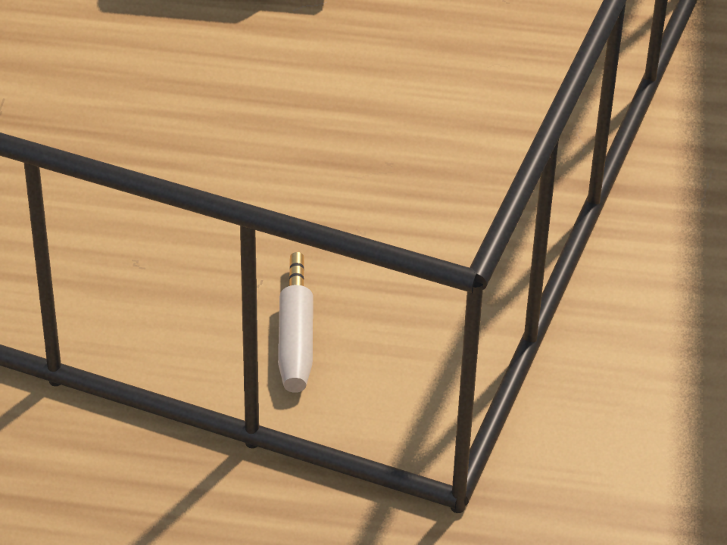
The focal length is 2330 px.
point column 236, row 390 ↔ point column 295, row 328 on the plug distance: 0.02 meters.
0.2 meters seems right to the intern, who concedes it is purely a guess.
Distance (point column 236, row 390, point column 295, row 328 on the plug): 0.02 meters.
